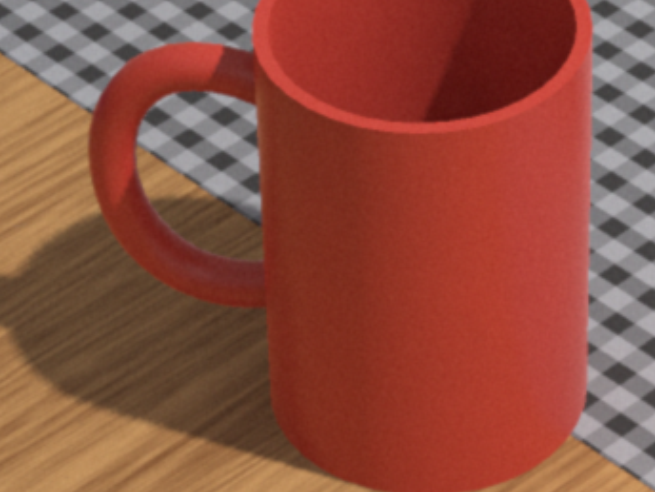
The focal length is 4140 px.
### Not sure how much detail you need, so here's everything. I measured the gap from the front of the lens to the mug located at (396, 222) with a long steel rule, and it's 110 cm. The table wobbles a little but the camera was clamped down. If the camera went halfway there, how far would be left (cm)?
Going by the figure you gave, it's 55 cm.

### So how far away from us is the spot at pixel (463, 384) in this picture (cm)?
113.8 cm.

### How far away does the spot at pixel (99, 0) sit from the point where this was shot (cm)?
134.4 cm from the camera.

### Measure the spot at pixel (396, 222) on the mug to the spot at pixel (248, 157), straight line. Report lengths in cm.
It comes to 18.7 cm.

